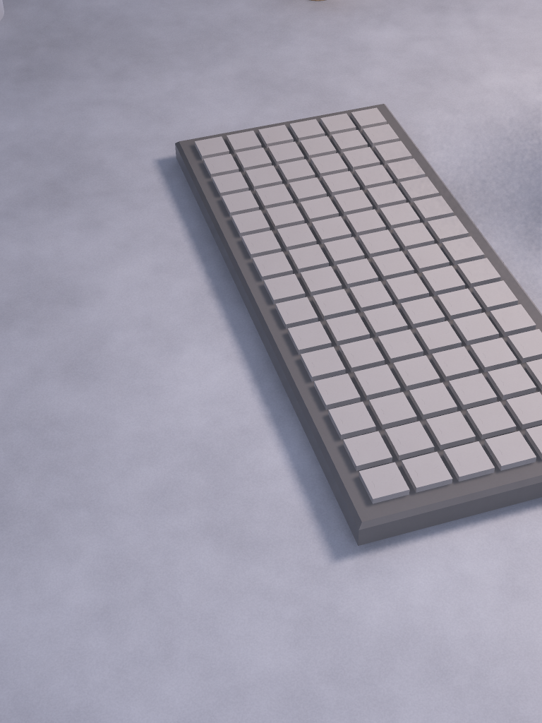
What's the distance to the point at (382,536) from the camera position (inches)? roughly 19.3 inches
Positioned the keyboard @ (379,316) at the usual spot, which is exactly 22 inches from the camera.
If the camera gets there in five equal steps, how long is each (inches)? 4.4 inches
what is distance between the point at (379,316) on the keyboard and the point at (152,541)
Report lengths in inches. roughly 6.1 inches
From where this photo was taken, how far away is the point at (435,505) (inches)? roughly 18.9 inches
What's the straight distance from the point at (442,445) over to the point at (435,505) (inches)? roughly 1.2 inches
